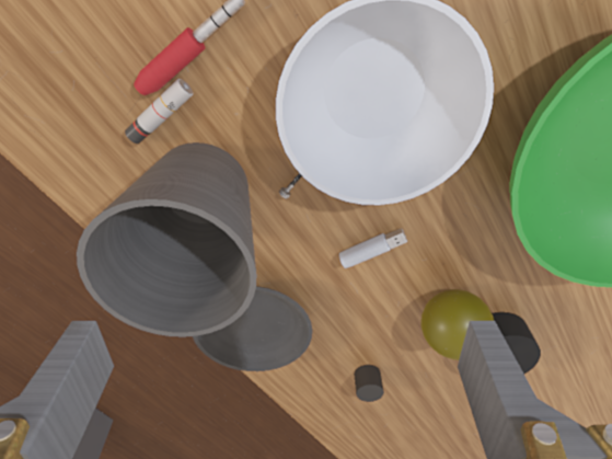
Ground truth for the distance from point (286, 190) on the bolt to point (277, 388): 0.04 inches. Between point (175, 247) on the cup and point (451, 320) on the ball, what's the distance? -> approx. 7.1 inches
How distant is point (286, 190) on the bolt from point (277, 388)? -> 0.04 inches can't be right. It looks like about 7.8 inches.
